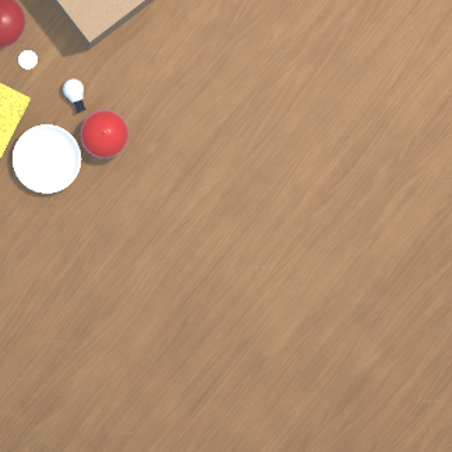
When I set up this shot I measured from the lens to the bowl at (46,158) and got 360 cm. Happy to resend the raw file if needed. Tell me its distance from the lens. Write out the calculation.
Distance = 360.0 cm (given)
Answer: 360.0 cm
